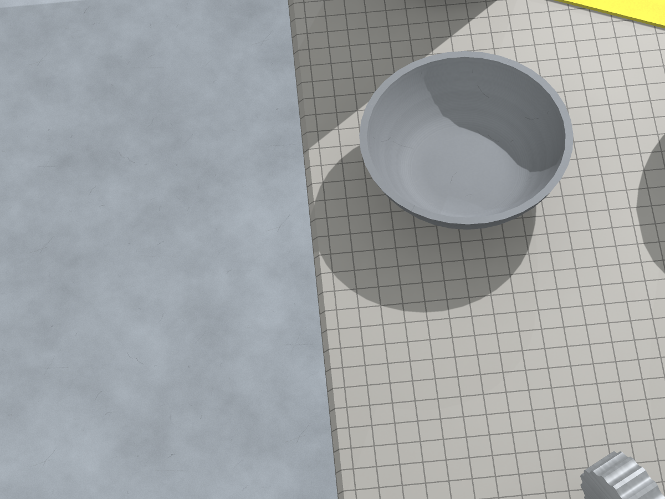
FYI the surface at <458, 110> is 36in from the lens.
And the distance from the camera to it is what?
Based on your figure, 36in.
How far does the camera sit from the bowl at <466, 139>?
35.8in from the camera.
